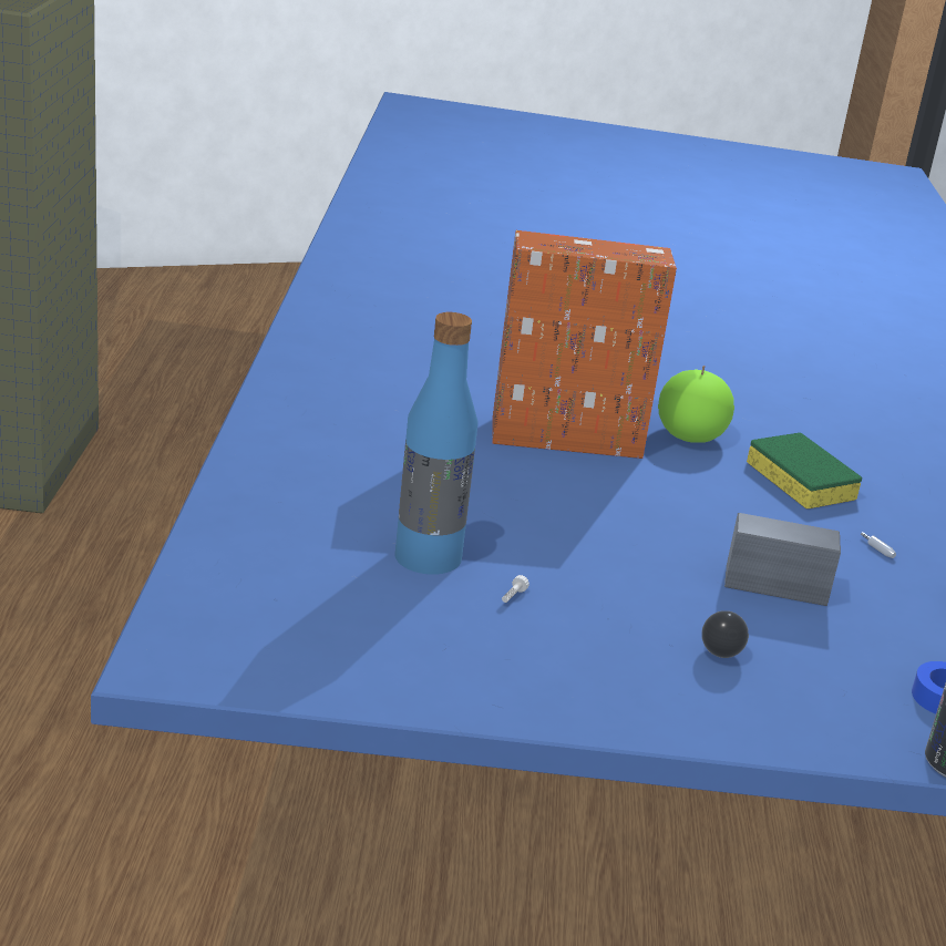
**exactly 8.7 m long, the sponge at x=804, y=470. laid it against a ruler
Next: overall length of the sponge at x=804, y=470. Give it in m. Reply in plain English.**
That 8.7 m doesn't fit this picture. I'd estimate 0.1 m.

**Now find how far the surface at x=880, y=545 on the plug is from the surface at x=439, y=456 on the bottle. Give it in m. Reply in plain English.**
approx 0.5 m

